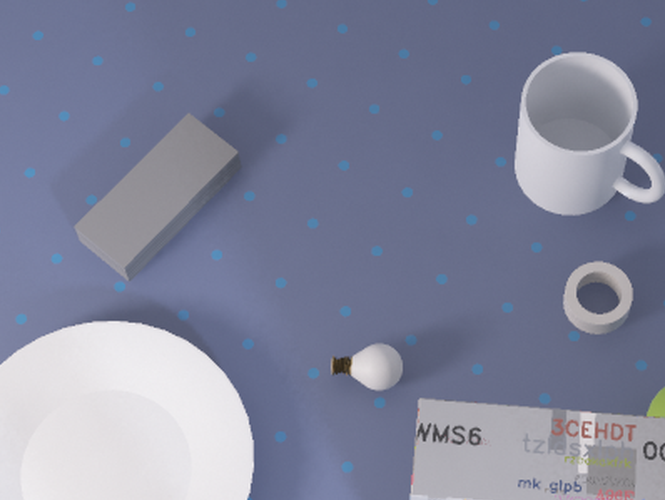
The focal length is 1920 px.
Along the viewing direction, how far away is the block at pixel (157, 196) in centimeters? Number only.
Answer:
136.3
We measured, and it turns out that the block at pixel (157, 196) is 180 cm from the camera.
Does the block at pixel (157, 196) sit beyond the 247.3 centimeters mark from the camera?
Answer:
no
